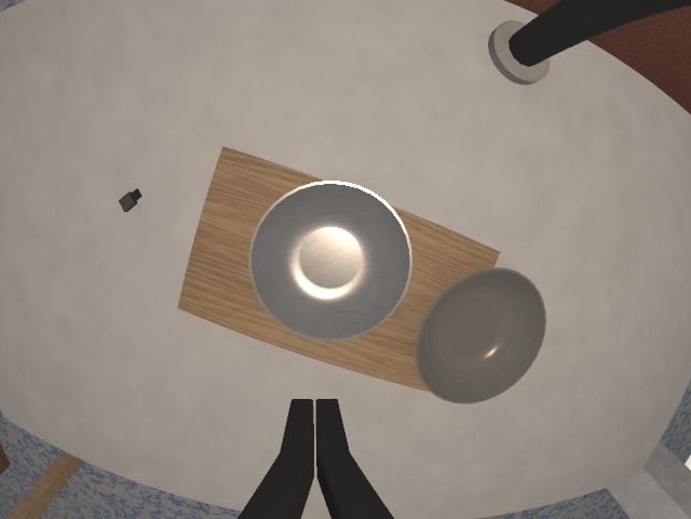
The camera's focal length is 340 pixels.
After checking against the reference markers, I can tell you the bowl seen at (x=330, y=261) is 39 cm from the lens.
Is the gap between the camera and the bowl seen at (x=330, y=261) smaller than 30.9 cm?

no

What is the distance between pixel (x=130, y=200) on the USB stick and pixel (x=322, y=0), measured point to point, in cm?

34.7

